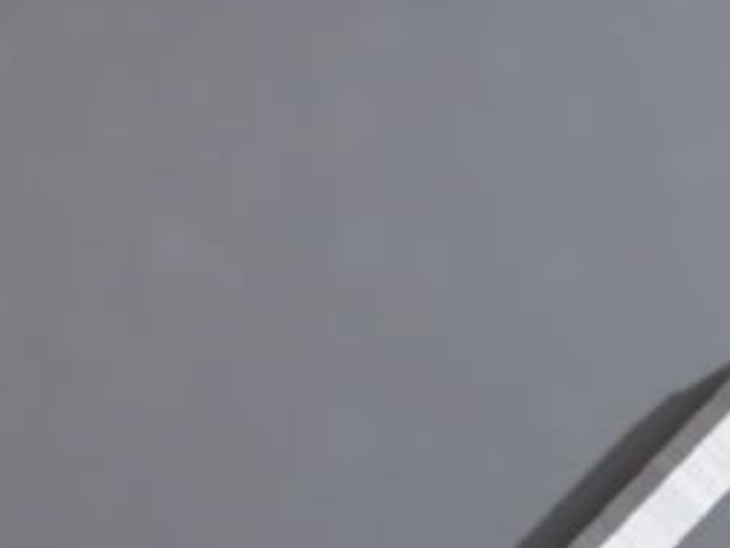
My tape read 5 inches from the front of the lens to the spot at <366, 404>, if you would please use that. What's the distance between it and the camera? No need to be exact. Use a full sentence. The camera sees the spot at <366, 404> at a depth of 5 inches.
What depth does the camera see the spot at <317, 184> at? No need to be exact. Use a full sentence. Seen from the camera, the spot at <317, 184> lies at a depth of 5 inches.
